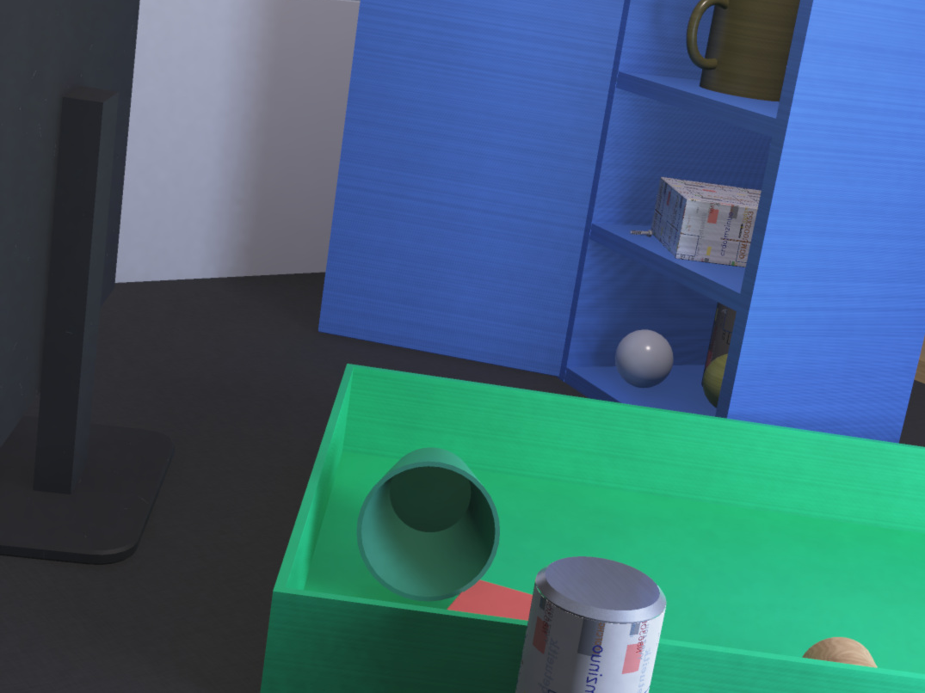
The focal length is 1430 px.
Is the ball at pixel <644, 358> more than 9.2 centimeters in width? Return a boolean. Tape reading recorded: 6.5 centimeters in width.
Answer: False
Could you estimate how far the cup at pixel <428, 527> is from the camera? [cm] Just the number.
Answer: 118.2
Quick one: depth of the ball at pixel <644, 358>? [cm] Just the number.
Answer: 163.1
